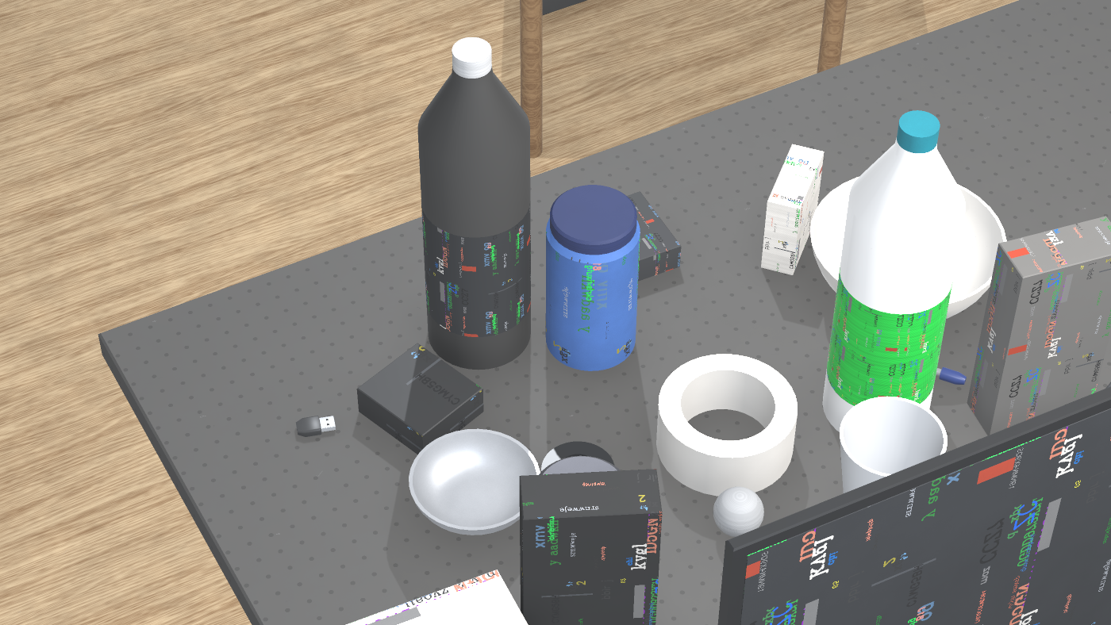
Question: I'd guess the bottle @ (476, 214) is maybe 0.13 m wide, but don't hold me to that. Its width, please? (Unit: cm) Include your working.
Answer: Depth ≈ 185.4 cm
Opposite edges: (421, 204), (530, 202)
Apparent span = sqrt((530 - 421)^2 + (204 - 202)^2) = 109 px
Focal length ≈ 2330 px
Actual span = depth * apparent span / focal length = 185.4 * 109 / 2330 = 8.7 cm
